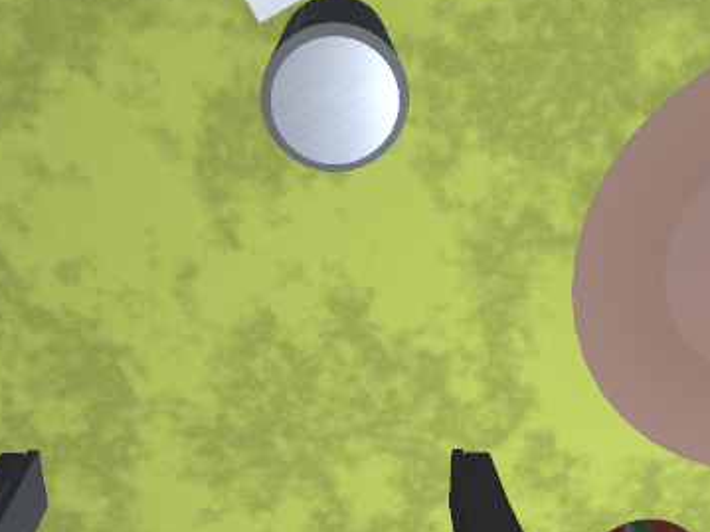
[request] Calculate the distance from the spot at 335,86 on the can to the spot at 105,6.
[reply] The distance is about 6.9 in.
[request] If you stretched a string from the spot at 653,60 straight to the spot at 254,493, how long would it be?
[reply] My estimate is 13 in.
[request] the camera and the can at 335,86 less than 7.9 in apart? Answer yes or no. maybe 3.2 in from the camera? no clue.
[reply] No
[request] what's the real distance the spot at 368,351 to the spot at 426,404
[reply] 1.9 in or so.
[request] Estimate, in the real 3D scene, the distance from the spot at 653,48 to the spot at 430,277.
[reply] Approximately 6.4 in.
